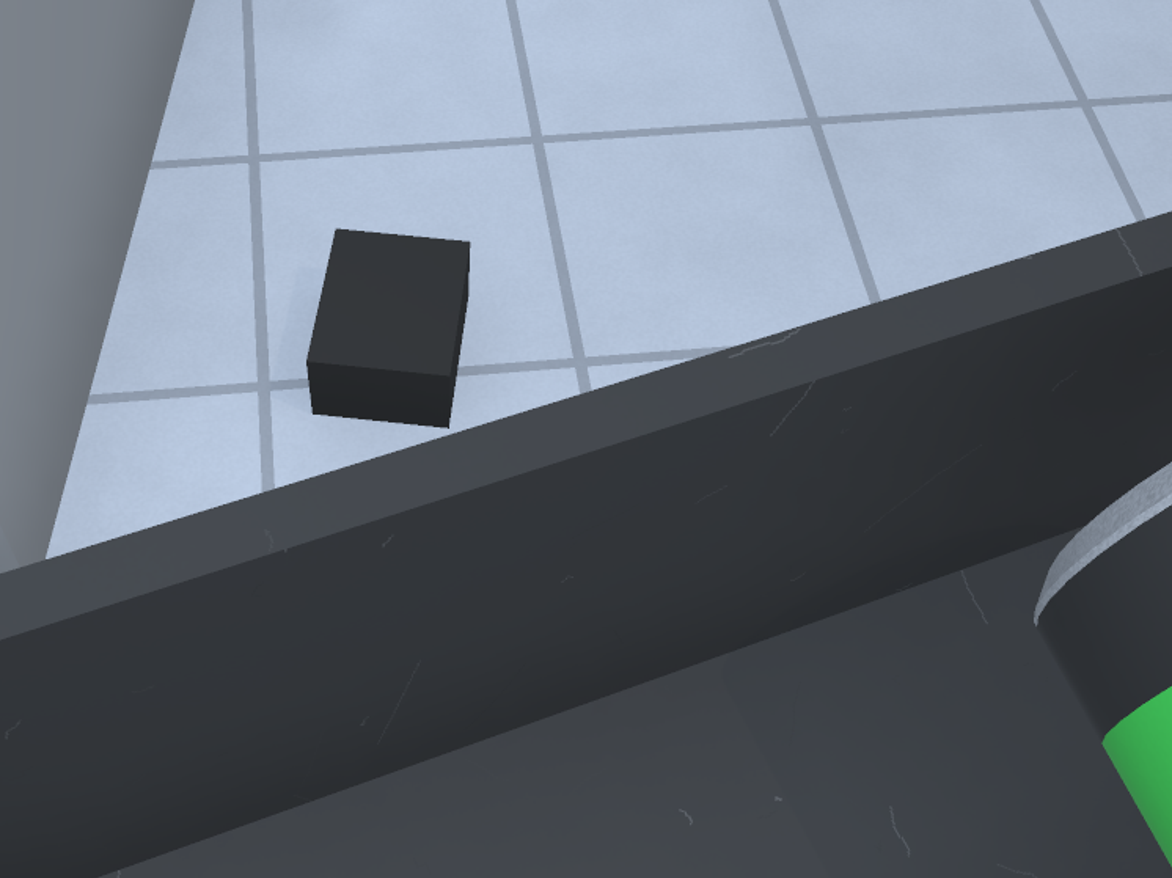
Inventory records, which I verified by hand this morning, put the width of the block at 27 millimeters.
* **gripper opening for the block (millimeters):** 27
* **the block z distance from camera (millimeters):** 265
